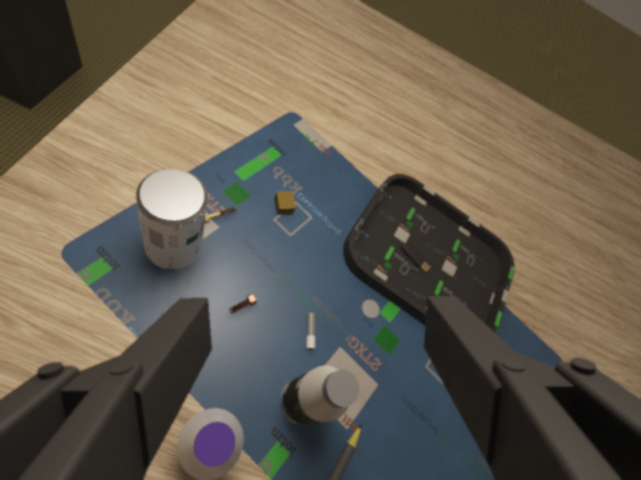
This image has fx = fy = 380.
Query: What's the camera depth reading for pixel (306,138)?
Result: The camera is 0.624 meters from pixel (306,138).
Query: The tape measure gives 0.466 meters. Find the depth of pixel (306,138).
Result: 0.466 meters, going by the figure you gave.
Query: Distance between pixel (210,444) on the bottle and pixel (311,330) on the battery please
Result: I get 0.152 meters.
